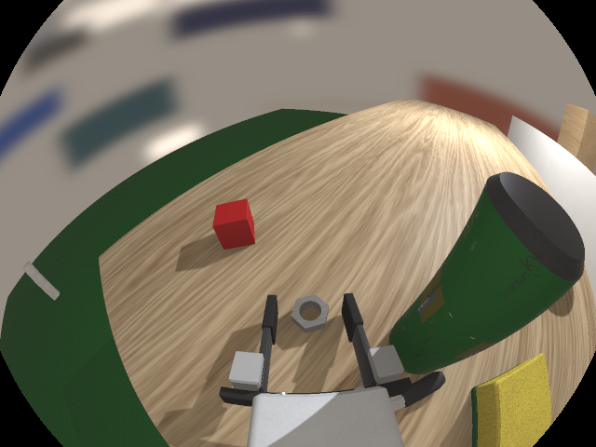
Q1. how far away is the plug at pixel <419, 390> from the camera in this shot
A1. 8.3 centimeters

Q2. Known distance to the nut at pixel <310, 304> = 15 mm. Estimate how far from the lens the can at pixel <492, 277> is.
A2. 3.9 centimeters

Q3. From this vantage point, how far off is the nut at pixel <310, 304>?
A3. I think there's been a mix-up: it looks like 15.1 centimeters, not 15 mm.

